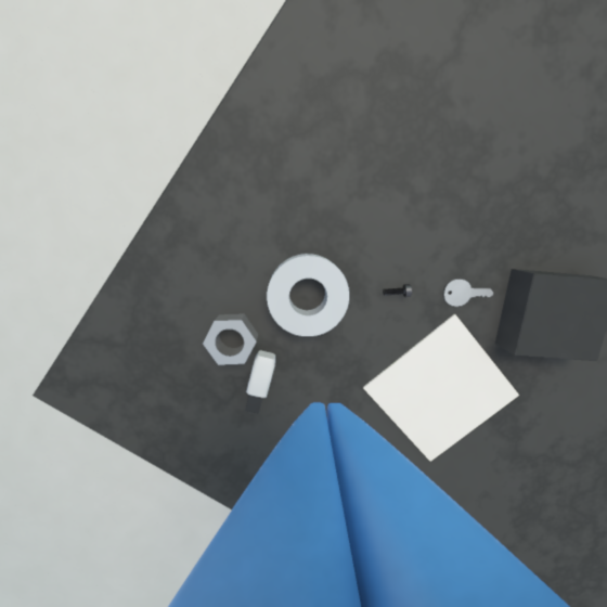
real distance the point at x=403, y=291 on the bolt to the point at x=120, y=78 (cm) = 117.5
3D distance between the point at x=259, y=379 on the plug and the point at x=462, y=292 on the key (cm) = 19.4
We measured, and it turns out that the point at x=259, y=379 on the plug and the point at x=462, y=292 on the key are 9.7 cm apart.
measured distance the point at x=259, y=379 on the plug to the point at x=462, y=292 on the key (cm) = 9.7
